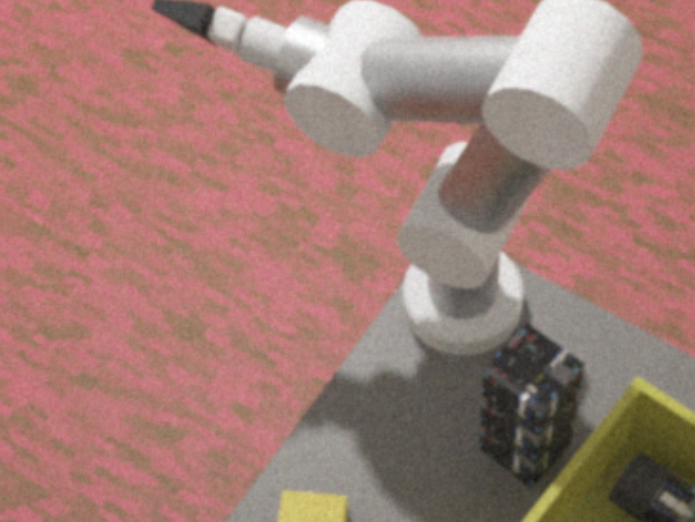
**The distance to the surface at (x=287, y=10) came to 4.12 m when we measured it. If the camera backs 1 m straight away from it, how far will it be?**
5.12 m.

